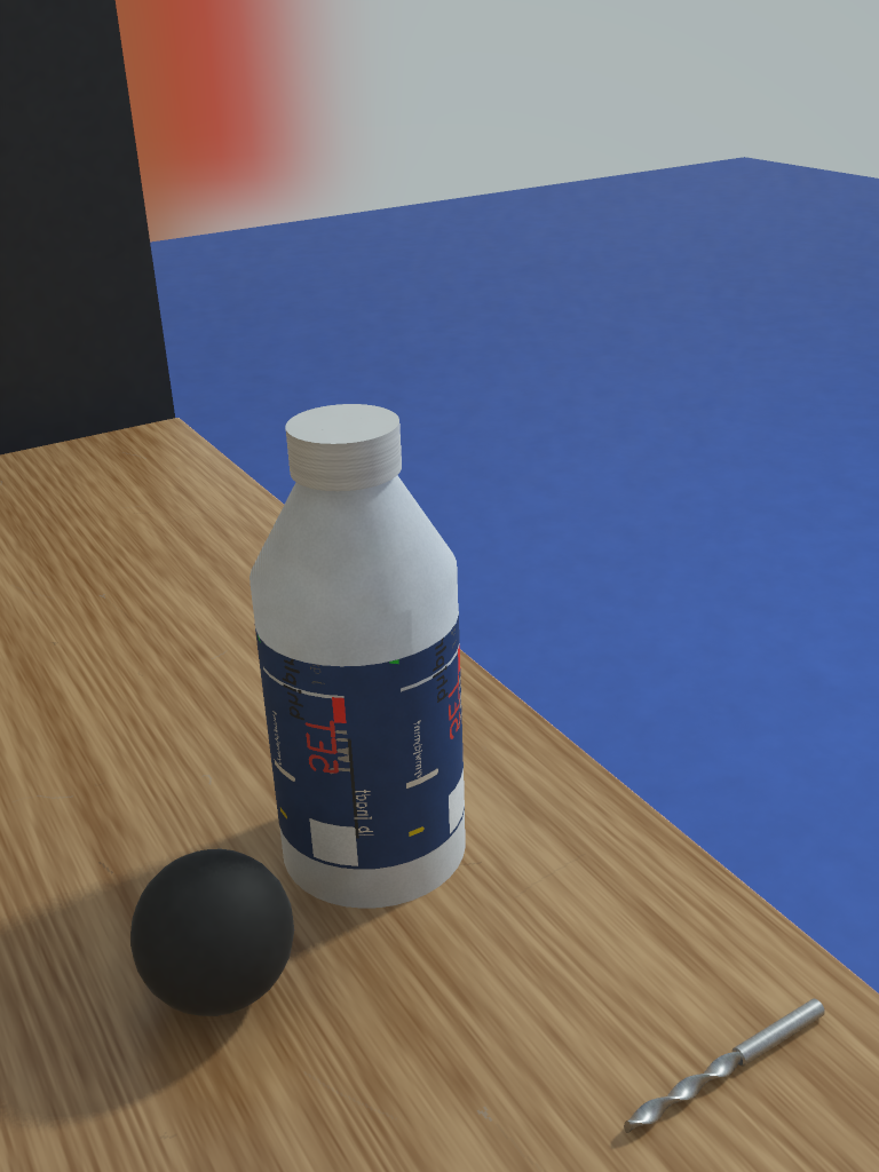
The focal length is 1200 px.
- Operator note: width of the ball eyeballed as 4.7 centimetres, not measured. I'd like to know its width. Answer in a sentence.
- Width-wise, the ball comes in at 4.1 centimetres.
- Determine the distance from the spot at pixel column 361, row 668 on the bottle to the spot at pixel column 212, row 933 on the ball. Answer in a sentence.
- The straight-line distance between the spot at pixel column 361, row 668 on the bottle and the spot at pixel column 212, row 933 on the ball is 7.6 centimetres.
